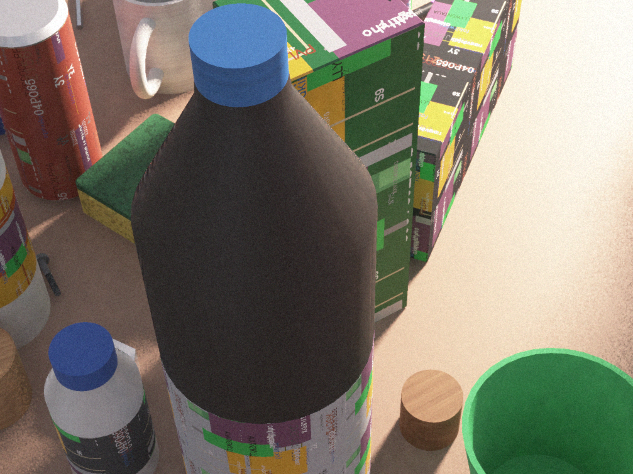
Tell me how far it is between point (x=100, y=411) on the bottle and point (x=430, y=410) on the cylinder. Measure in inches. 6.6
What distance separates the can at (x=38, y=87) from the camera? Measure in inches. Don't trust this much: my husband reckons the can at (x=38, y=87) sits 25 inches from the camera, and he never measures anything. 25.7
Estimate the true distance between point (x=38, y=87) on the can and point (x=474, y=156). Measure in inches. 10.9
